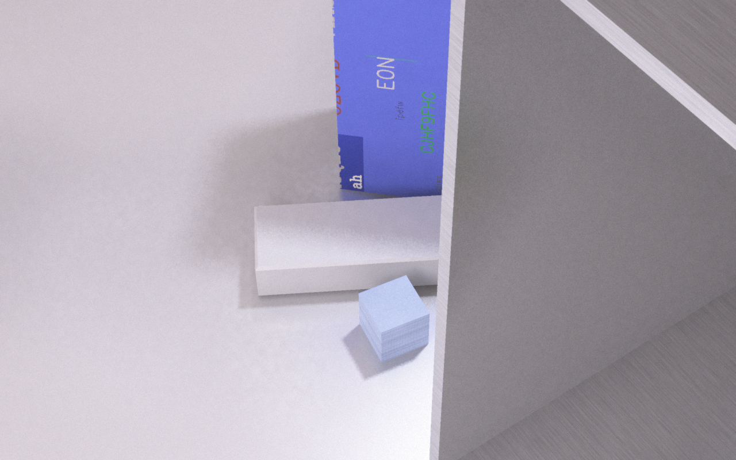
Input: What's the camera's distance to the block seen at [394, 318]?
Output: 60.7 centimetres
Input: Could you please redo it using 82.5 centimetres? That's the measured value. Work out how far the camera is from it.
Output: 82.5 centimetres
